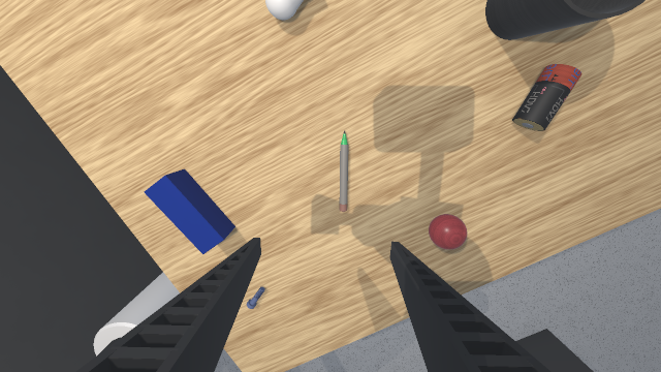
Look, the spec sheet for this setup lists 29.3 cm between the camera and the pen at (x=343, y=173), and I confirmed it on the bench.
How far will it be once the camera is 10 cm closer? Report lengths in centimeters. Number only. 19.3
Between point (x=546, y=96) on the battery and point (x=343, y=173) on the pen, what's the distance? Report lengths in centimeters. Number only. 22.7
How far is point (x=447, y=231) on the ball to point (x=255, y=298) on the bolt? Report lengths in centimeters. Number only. 26.1
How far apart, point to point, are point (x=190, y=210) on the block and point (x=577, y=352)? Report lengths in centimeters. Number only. 217.9
